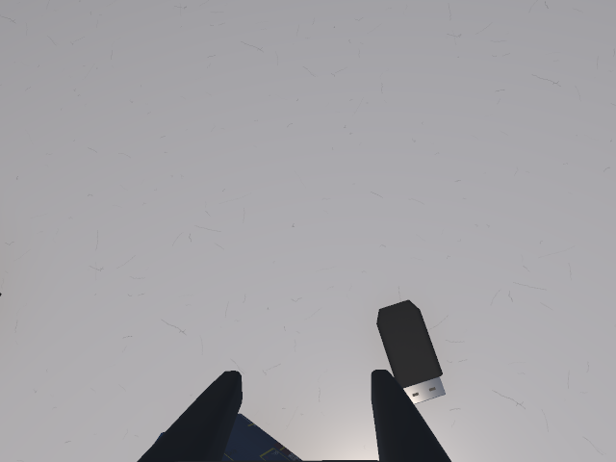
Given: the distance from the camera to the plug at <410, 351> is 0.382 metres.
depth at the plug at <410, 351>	0.382 metres
